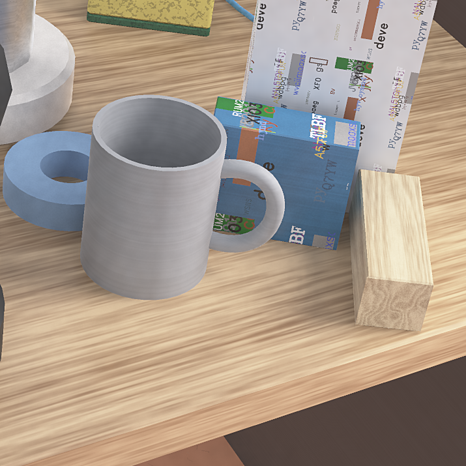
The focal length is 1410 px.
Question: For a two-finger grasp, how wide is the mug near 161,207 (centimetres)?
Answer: roughly 10.5 cm

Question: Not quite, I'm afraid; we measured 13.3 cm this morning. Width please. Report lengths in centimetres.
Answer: 13.3 cm

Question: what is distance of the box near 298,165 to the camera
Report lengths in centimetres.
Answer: roughly 100.8 cm

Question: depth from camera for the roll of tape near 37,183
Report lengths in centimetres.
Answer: roughly 100.5 cm

